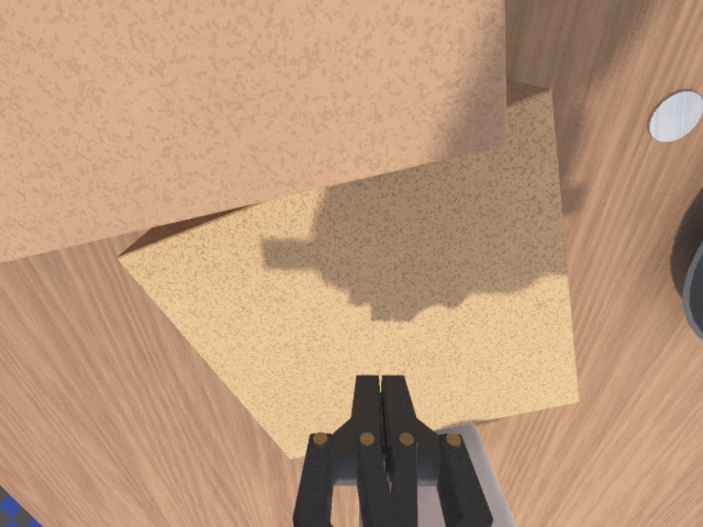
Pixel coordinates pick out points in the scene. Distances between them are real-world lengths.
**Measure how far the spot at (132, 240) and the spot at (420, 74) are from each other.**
Estimated: 187 millimetres.

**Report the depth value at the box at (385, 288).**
It's 163 millimetres away.

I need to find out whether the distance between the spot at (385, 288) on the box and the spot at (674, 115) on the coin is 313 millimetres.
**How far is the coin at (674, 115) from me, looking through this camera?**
I'd estimate 153 millimetres.

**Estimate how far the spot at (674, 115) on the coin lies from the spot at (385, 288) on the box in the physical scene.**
About 148 millimetres, straight-line.

